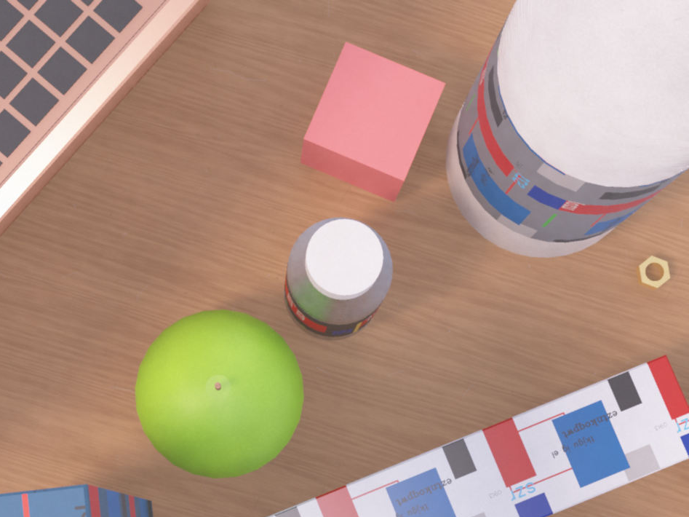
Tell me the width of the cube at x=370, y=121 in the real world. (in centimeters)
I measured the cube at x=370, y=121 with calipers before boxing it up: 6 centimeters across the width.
6
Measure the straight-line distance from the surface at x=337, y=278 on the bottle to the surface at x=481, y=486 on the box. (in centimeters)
15.6
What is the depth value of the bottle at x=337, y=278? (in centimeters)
83.3
